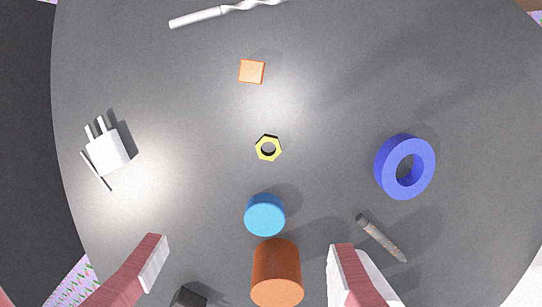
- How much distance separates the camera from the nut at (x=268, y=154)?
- About 19.5 centimetres.
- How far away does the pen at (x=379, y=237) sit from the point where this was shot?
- About 21.7 centimetres.
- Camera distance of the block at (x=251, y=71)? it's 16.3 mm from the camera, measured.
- I think there's been a mix-up: it looks like 16.3 centimetres, not 16.3 mm.
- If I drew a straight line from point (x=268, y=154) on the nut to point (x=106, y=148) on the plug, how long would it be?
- About 15.3 centimetres.
